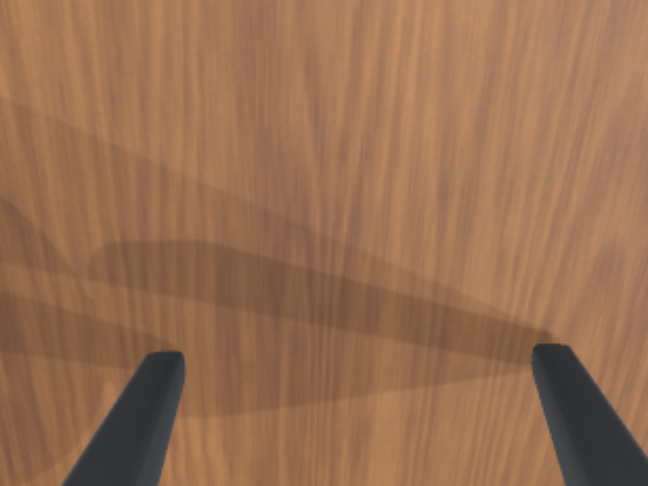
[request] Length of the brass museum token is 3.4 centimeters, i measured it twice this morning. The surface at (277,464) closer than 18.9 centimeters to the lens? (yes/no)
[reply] Yes
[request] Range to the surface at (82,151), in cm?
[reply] 9.9 centimeters, roughly.
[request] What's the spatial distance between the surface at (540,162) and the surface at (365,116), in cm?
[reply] Approximately 2.5 centimeters.
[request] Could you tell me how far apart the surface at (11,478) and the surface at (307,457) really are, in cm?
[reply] Straight line: 5.2 centimeters.
